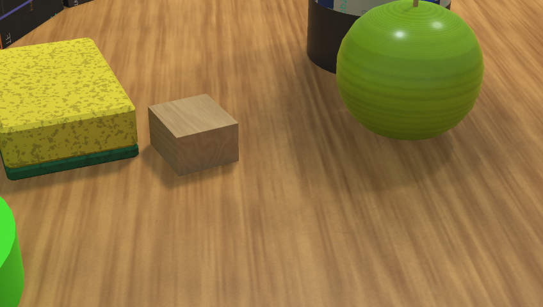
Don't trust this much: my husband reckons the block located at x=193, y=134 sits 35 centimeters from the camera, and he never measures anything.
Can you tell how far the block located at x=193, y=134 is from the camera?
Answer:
Roughly 38.8 centimeters.
